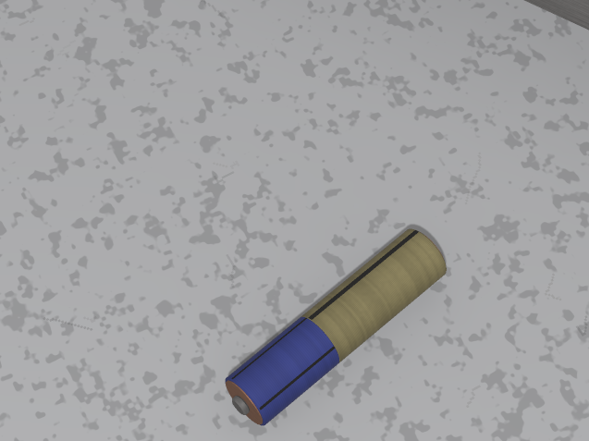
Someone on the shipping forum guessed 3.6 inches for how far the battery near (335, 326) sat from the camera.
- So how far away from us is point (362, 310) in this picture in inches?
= 10.9
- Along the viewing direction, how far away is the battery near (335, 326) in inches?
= 10.8
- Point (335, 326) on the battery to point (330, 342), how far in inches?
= 0.1
